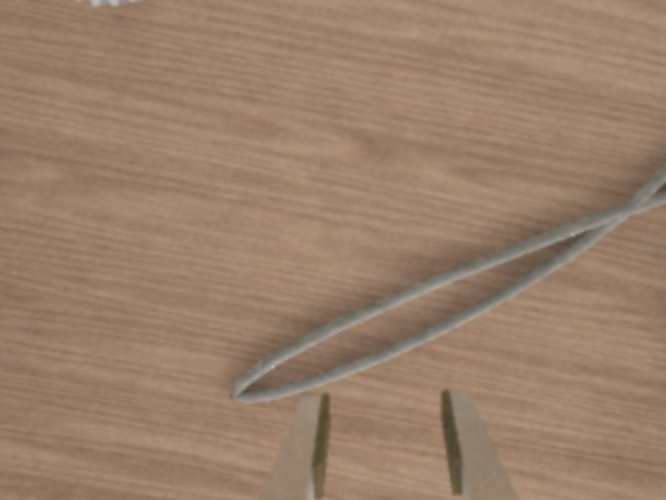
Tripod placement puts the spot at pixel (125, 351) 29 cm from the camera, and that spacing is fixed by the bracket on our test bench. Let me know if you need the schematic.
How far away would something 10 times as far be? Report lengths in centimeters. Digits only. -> 290
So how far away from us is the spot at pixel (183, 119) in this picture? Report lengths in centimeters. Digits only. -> 25
